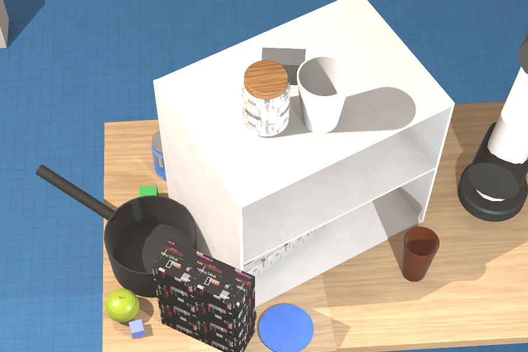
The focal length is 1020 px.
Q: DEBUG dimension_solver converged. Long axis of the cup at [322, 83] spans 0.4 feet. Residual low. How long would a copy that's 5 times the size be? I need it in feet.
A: It works out to 2 feet.
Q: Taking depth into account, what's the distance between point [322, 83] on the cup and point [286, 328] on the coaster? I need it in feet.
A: Point [322, 83] on the cup and point [286, 328] on the coaster are 1.5 feet apart.
